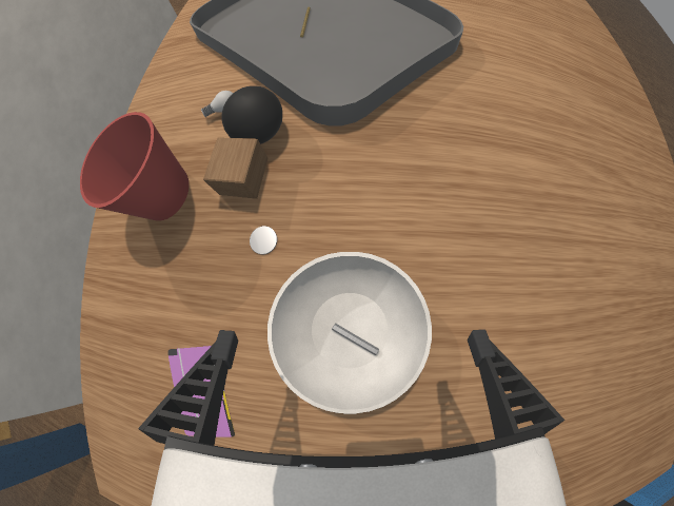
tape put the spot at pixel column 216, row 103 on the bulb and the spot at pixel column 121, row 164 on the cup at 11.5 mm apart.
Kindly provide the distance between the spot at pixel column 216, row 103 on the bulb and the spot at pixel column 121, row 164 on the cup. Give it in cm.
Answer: I think there's been a mix-up: it looks like 11.5 cm, not 11.5 mm.
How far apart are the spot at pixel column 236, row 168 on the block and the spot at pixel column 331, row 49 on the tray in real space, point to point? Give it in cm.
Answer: 19.4 cm
